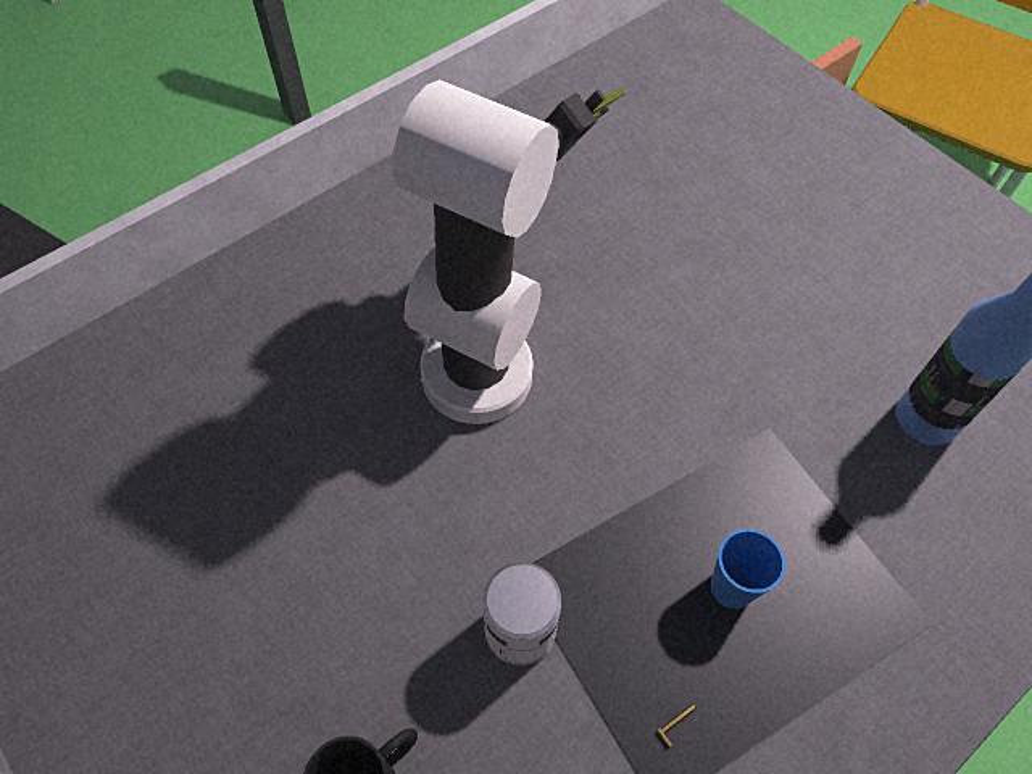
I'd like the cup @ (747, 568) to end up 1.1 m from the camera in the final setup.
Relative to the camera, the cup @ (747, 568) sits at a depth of 0.935 m.
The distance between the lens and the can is 0.813 m.
